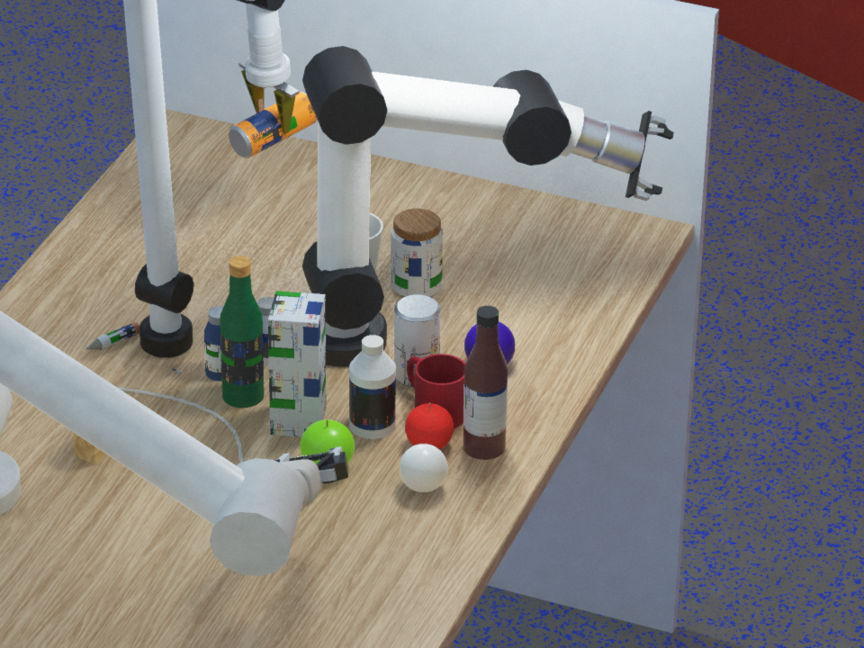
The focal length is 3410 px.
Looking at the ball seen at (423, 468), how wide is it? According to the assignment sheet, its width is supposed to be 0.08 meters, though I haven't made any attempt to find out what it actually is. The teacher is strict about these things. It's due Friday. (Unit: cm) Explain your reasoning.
Distance ≈ 466.2 cm
Edges: (400, 468), (446, 468)
Size in pixels = 446 - 400 = 46 px
True size = distance × size in pixels / focal length = 466.2 × 46 / 3410 = 6.3 cm
